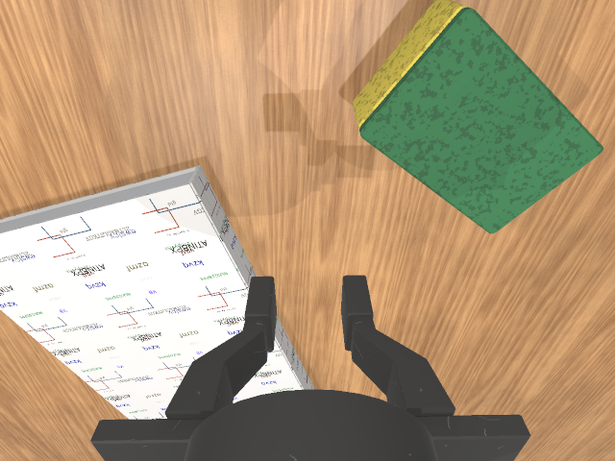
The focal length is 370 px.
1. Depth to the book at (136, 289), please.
23 centimeters
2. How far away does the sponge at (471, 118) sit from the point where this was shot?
14.4 centimeters
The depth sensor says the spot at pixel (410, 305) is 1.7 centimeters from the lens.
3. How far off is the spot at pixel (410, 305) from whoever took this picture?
I think there's been a mix-up: it looks like 26.7 centimeters, not 1.7 centimeters.
